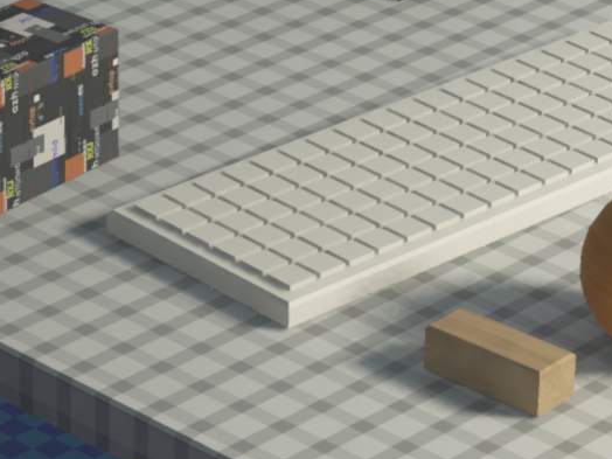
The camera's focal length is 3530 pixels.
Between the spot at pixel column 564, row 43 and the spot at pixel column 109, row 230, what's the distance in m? The direct distance between the spot at pixel column 564, row 43 and the spot at pixel column 109, row 230 works out to 0.31 m.
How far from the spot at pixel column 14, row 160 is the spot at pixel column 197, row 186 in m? A string stretched from the spot at pixel column 197, row 186 to the spot at pixel column 14, row 160 would measure 0.09 m.
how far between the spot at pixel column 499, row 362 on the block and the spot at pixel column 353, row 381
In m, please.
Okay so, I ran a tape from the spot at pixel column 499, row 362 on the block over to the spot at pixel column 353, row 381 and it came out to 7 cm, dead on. The distance from the spot at pixel column 499, row 362 on the block to the spot at pixel column 353, row 381 is 0.07 m.
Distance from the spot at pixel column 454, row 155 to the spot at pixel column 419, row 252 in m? A straight line from the spot at pixel column 419, row 252 to the spot at pixel column 454, row 155 would be 0.1 m long.
